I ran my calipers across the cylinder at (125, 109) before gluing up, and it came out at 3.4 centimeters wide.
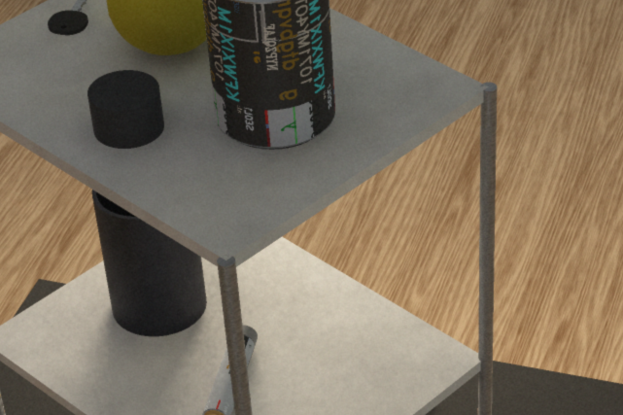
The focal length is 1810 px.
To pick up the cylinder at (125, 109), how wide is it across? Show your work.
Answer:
Physical span ≈ 3.4 cm (from the question)
There's nothing to calculate: the width is 3.4 cm.
